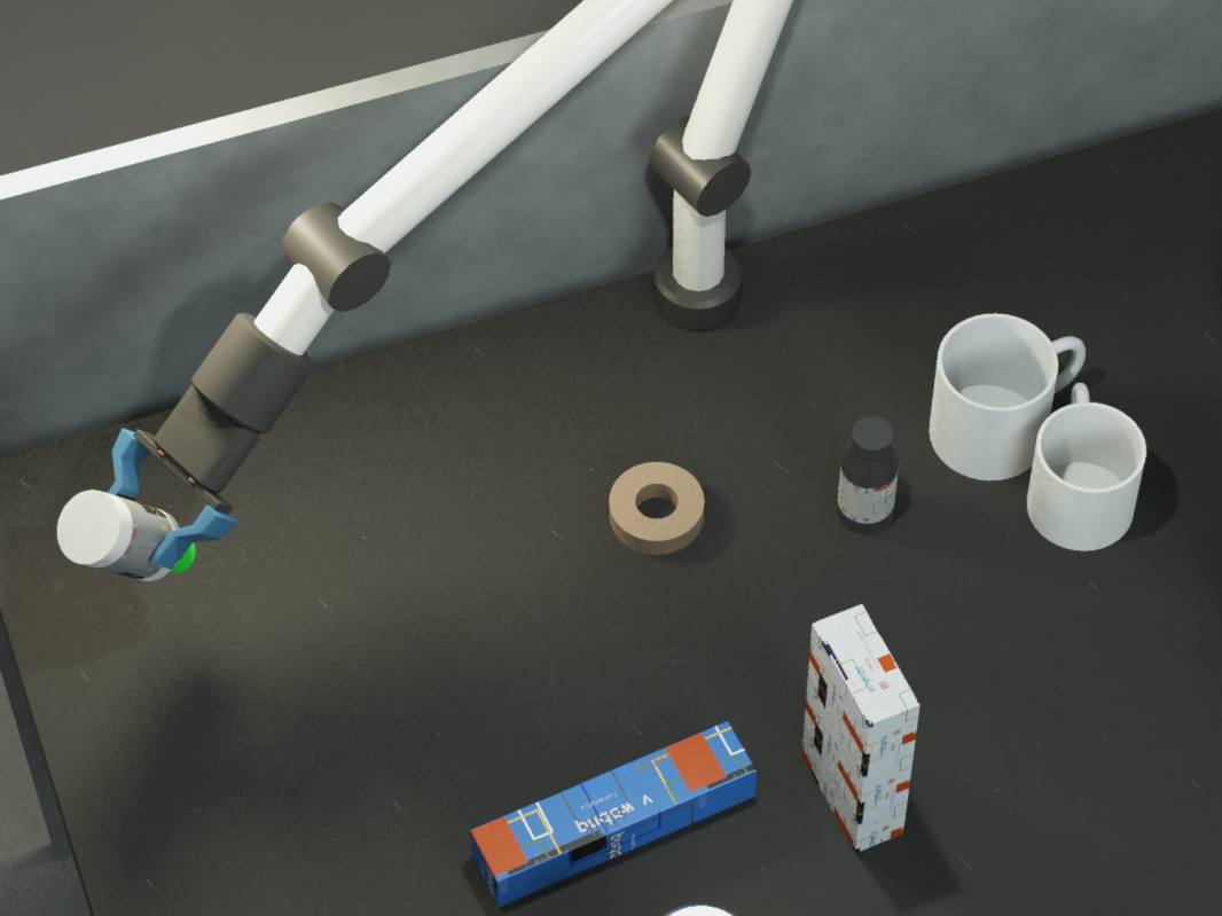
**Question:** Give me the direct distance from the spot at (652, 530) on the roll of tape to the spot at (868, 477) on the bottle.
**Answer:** 0.17 metres.

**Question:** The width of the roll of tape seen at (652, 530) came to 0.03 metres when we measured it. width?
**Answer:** 0.03 metres.

